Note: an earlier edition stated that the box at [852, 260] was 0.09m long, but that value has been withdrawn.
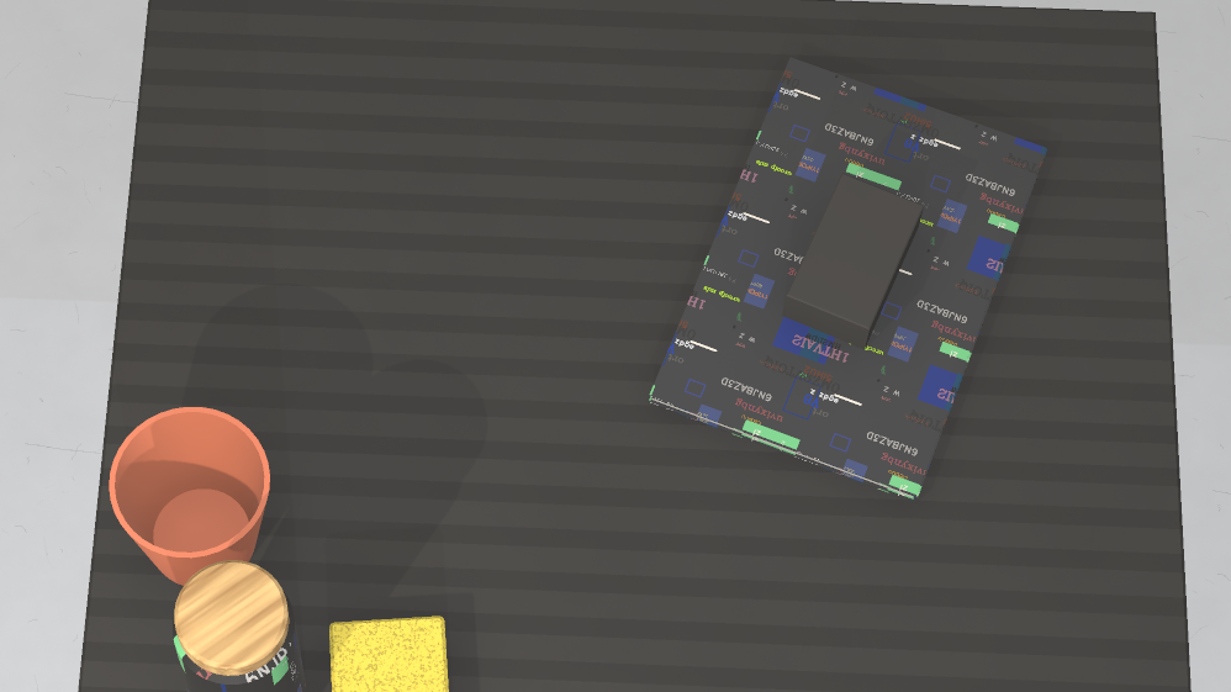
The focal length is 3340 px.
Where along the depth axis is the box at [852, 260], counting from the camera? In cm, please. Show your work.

True span: about 8.8 cm
Edges: (821, 331), (883, 190)
Span in the image = sqrt((883 - 821)^2 + (331 - 190)^2) = 154 px
Depth = focal length * true span / span in the image = 3340 * 8.8 / 154 = 190.9 cm
